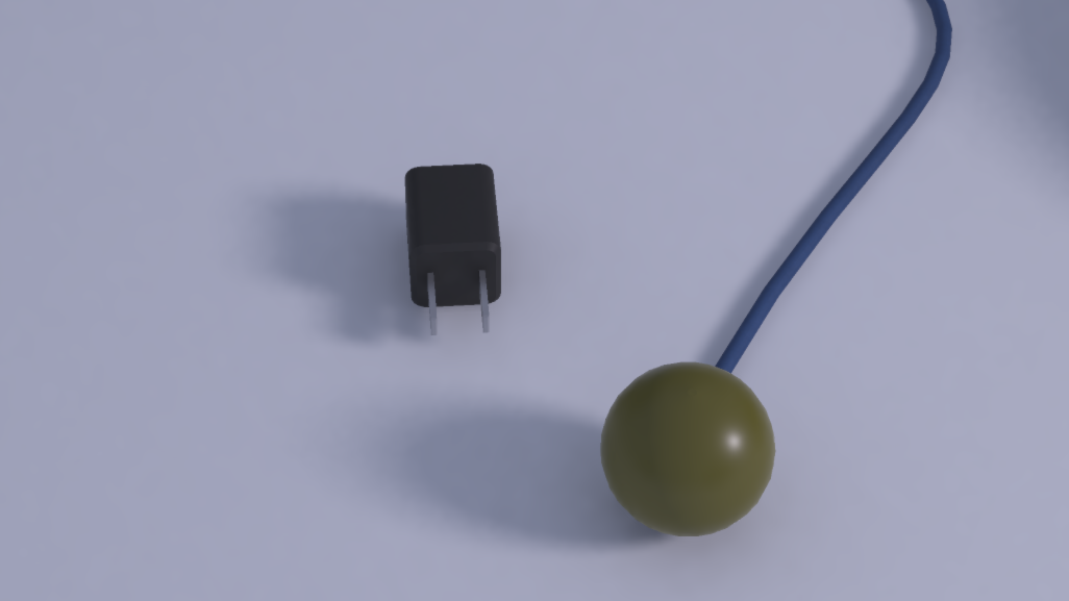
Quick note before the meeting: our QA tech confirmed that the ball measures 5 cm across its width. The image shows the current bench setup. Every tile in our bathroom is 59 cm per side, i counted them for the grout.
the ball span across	5 cm.
